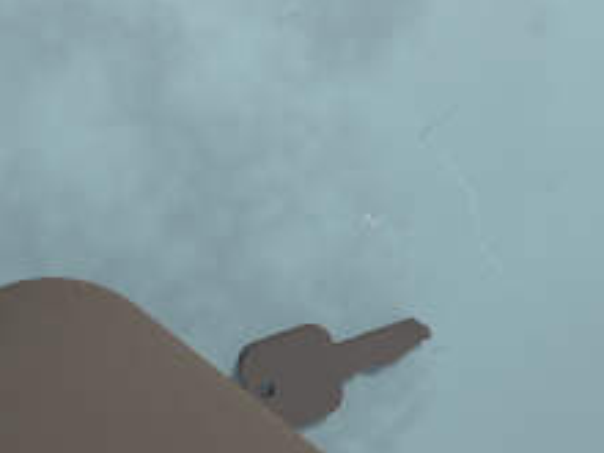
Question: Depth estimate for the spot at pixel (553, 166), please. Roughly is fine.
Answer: Approx. 0.2 metres.

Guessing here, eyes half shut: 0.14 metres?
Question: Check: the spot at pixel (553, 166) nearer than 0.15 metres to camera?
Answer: No.

